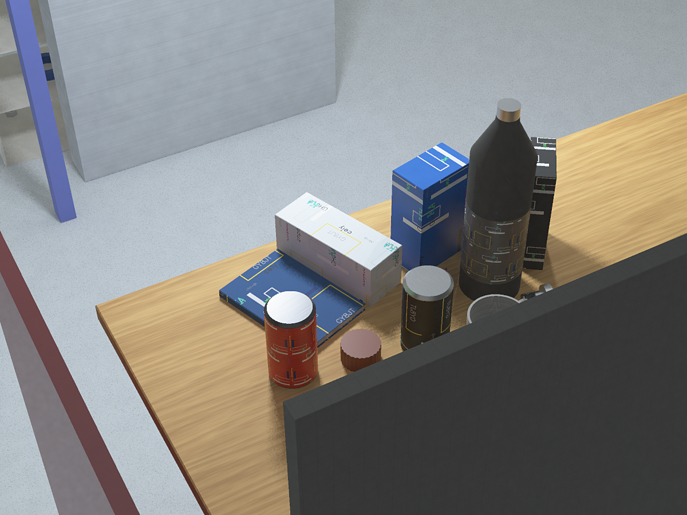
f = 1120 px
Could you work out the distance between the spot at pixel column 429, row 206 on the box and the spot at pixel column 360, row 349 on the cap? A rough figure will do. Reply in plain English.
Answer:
Somewhere around 22 cm.
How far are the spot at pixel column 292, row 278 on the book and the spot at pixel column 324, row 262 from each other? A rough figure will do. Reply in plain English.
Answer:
About 5 cm apart.
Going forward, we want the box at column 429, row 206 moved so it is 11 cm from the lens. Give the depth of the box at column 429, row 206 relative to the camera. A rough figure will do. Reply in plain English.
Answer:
I'd estimate 155 cm.
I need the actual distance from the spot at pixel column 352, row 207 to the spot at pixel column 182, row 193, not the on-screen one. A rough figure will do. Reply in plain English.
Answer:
My estimate is 48 cm.
